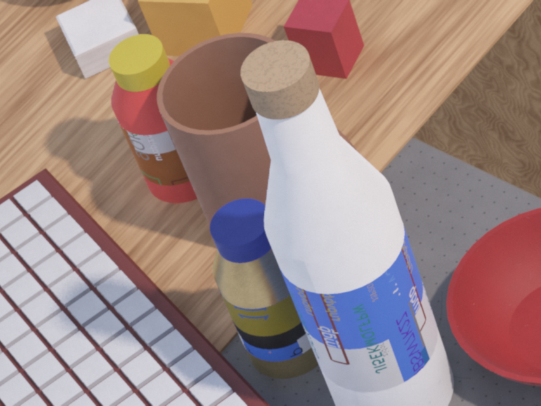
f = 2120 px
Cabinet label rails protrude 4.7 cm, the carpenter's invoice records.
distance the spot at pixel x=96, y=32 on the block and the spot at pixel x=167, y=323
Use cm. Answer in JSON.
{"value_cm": 23.5}

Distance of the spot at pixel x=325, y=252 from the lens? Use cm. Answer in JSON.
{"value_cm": 93.1}

